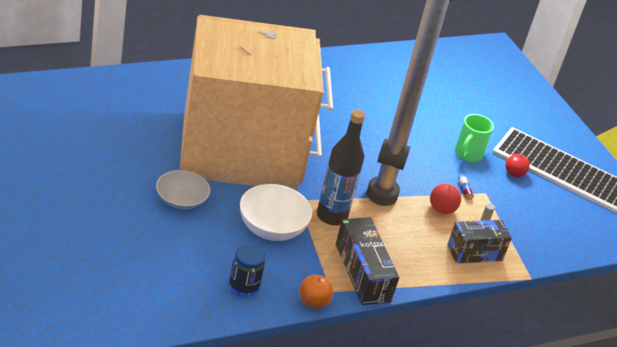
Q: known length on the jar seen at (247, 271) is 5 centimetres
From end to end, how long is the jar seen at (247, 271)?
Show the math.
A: True span: about 5.0 cm, as given
Answer: 5.0 cm
